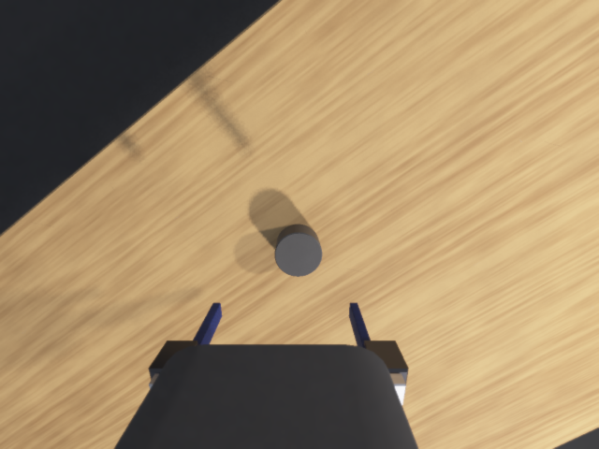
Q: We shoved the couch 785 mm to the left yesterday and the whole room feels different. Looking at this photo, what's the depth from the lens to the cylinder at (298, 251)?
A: 209 mm.
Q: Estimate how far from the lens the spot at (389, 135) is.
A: 211 mm.
